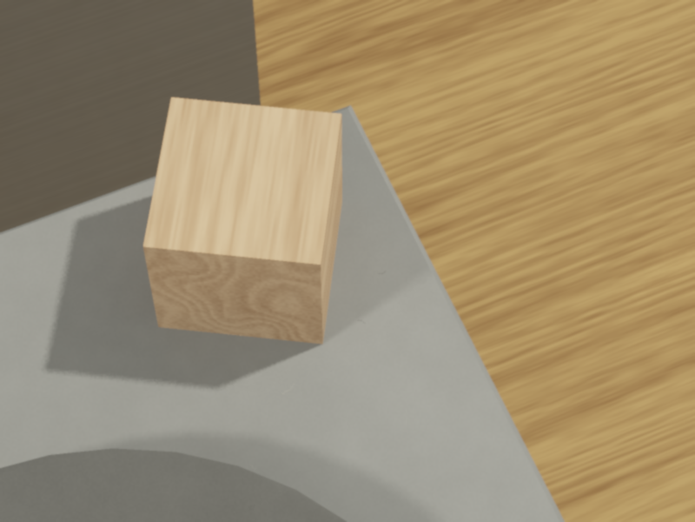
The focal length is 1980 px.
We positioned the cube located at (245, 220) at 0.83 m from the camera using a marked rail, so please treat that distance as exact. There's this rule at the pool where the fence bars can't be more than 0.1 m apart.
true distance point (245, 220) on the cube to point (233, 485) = 0.11 m
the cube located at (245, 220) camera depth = 0.83 m
